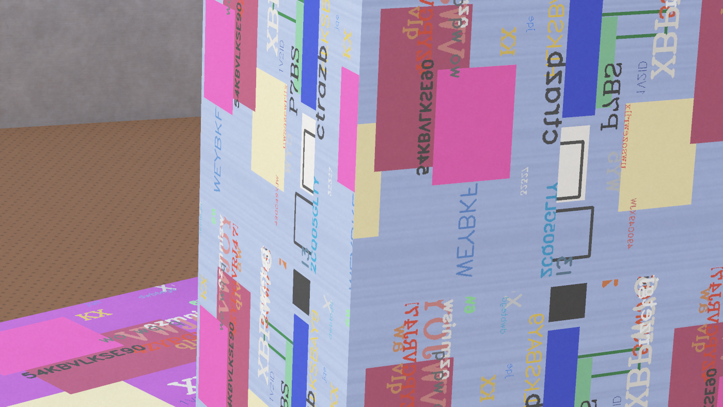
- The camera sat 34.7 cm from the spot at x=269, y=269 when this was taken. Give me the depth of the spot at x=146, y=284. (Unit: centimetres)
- Seen from the camera, the spot at x=146, y=284 lies at a depth of 285.4 cm.
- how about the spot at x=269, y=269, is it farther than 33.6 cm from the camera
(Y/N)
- Y
